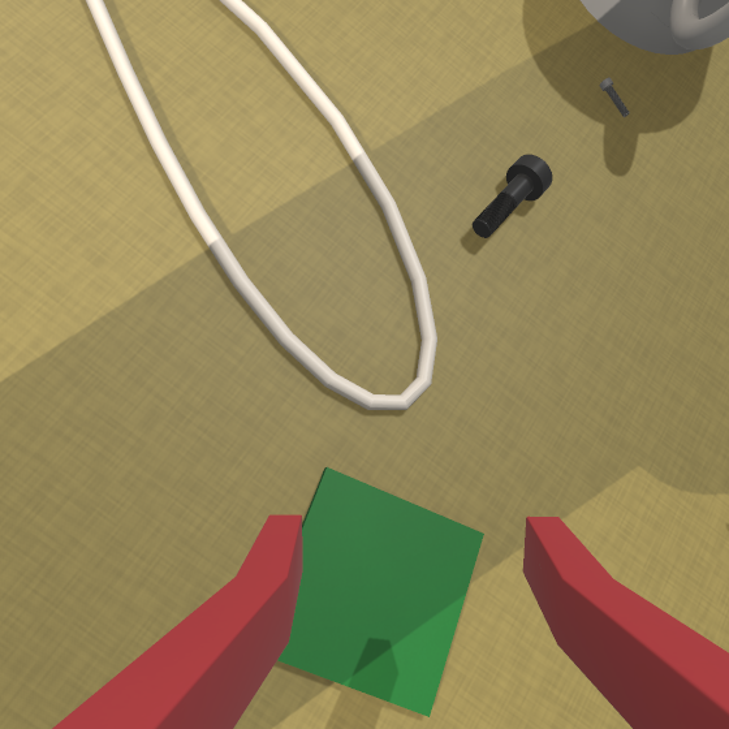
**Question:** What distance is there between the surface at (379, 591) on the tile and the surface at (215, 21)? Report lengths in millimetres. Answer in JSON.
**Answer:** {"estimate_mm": 197}

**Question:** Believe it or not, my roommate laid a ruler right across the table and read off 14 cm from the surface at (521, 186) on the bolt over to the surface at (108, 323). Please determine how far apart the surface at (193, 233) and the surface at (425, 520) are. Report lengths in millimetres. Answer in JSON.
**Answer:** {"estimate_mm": 111}

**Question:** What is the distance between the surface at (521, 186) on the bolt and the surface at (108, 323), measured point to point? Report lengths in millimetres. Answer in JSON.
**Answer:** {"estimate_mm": 140}

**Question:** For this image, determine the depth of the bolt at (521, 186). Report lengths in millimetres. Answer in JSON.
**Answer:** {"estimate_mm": 209}

